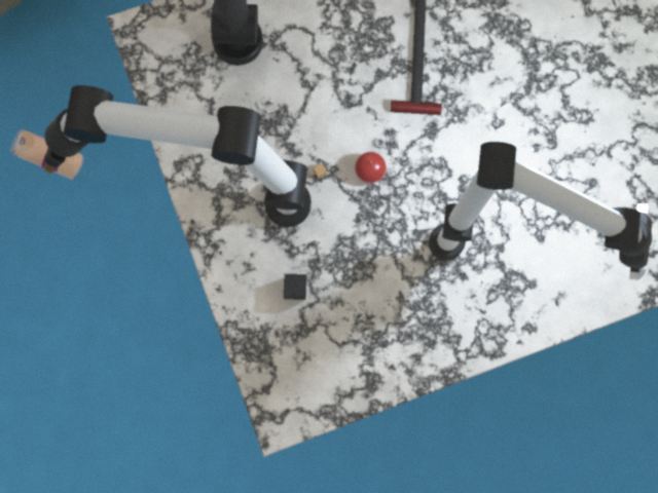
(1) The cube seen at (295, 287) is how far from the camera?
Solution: About 215 cm
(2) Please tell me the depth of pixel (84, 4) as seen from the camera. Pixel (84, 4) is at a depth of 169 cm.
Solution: 169 cm
